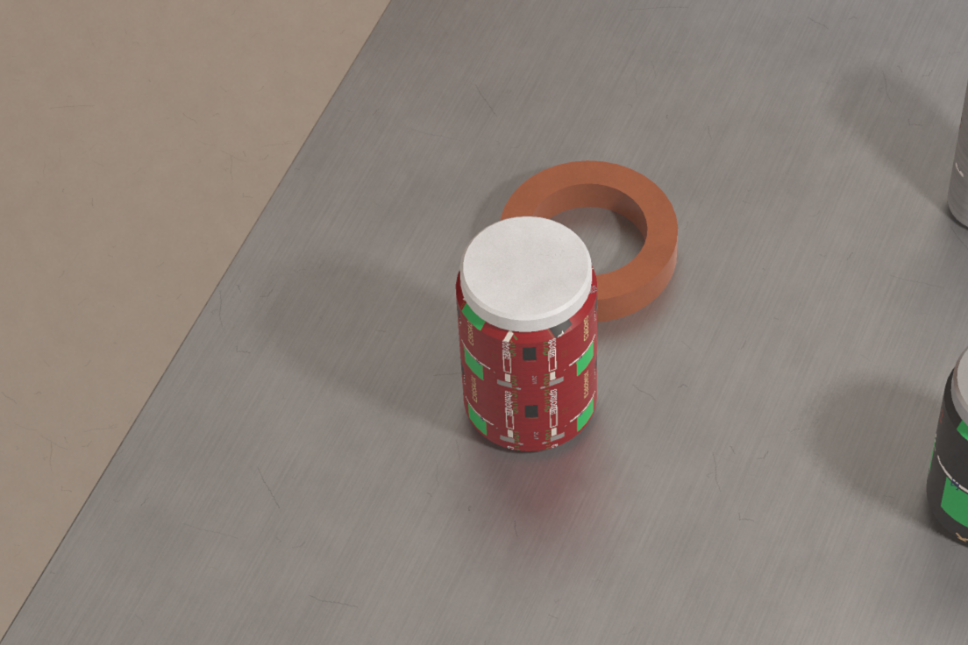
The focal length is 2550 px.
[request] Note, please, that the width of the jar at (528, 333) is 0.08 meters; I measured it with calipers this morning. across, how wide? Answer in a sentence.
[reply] The jar at (528, 333) measures 0.08 meters across.
